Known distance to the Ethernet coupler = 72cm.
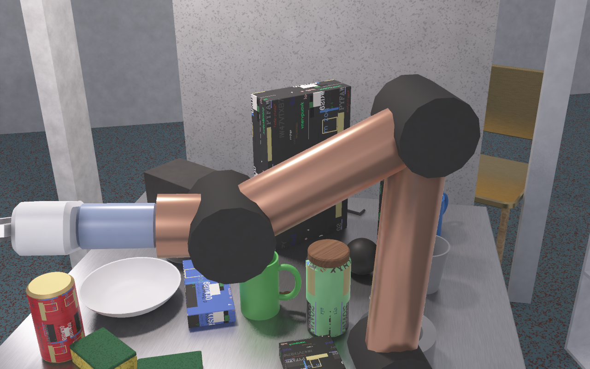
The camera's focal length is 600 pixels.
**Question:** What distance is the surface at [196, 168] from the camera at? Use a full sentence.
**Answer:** Along the camera's viewing axis, the surface at [196, 168] is 132.8cm out.

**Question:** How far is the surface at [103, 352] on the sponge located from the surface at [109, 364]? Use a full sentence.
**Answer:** Between the surface at [103, 352] on the sponge and the surface at [109, 364], the distance is 3.1cm.

